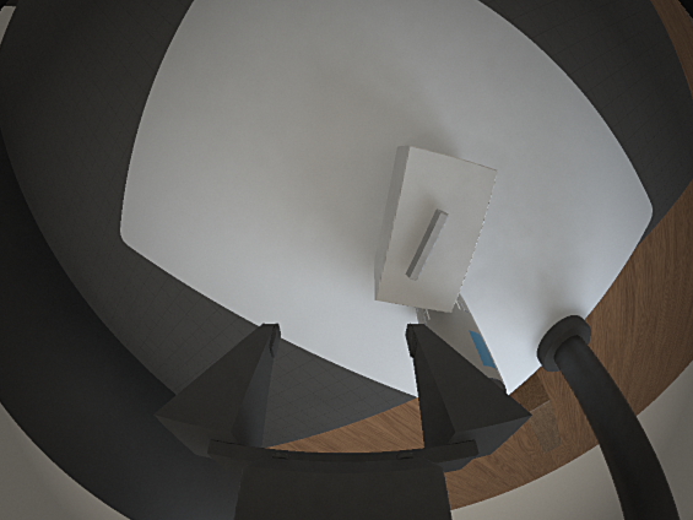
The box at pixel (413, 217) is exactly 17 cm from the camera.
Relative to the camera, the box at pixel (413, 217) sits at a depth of 17 cm.
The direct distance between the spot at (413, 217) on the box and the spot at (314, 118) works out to 13 cm.
